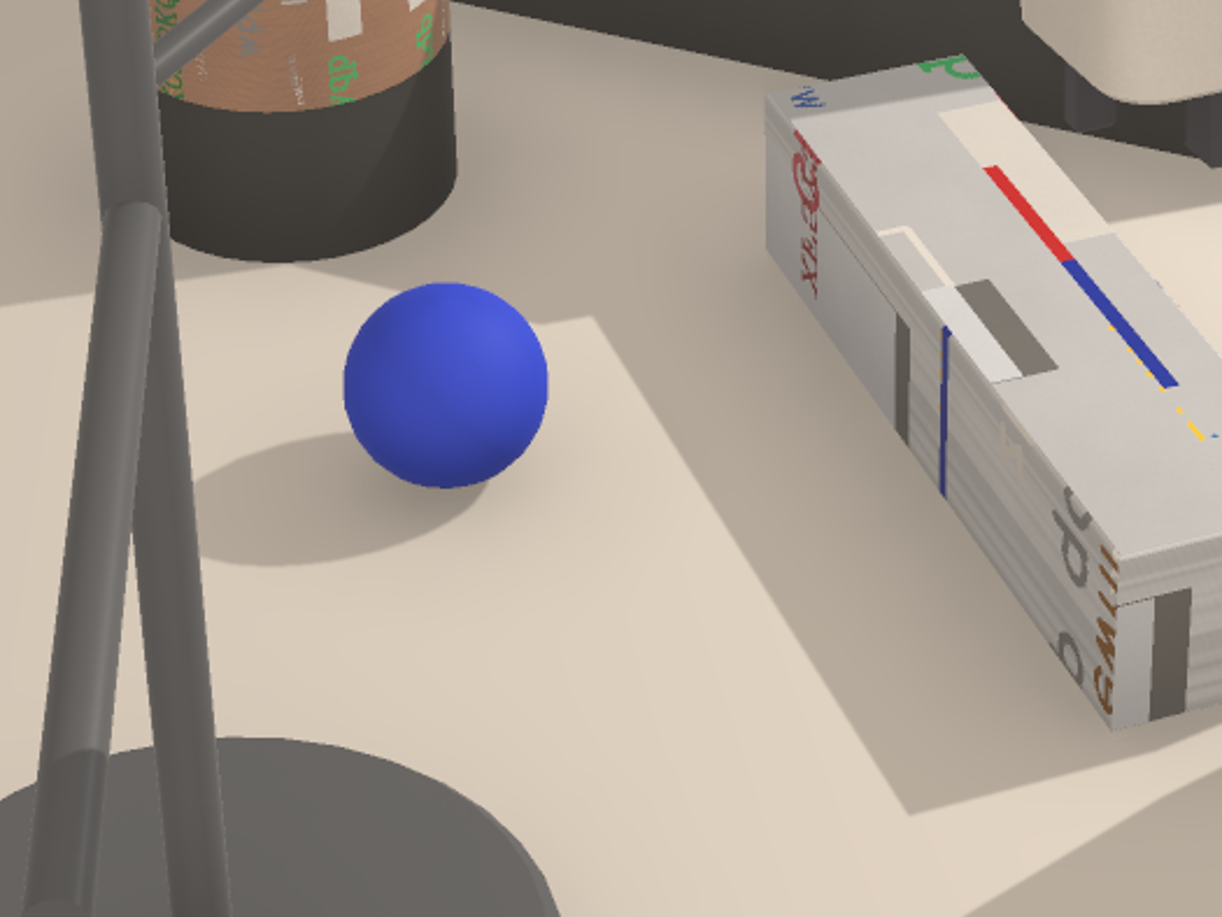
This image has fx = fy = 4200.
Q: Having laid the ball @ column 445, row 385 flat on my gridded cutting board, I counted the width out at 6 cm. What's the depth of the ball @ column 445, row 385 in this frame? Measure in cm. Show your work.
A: Real size = 6.0 cm, as given
Edge pixels: (343, 385), (548, 385)
Apparent size = 548 - 343 = 205 px
Depth = focal length · real size / apparent size = 4200 · 6.0 / 205 = 122.9 cm
